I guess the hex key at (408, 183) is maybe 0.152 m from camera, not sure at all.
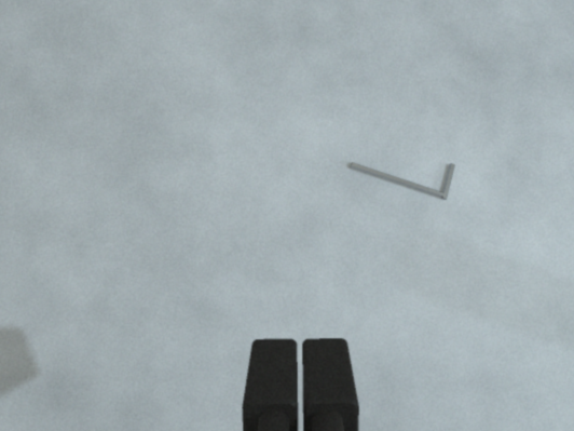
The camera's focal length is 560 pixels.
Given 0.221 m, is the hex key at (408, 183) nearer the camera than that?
no

